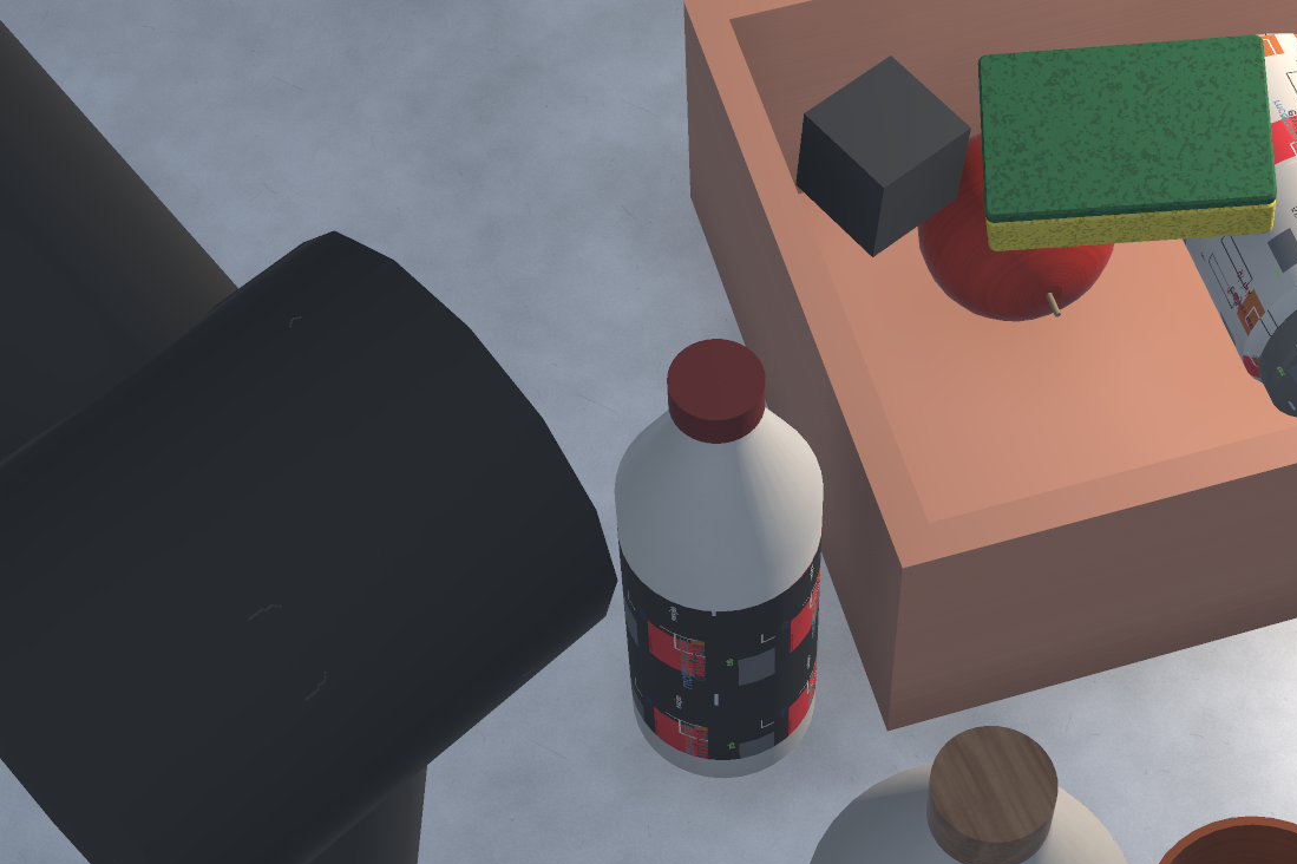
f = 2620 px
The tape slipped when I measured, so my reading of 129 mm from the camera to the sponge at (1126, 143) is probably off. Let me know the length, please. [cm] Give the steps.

Distance: about 96.4 cm
Edge pixels: (983, 154), (1271, 133)
Apparent span = sqrt((1271 - 983)^2 + (154 - 133)^2) = 289 px
Real span = distance * apparent span / focal length = 96.4 * 289 / 2620 = 10.6 cm
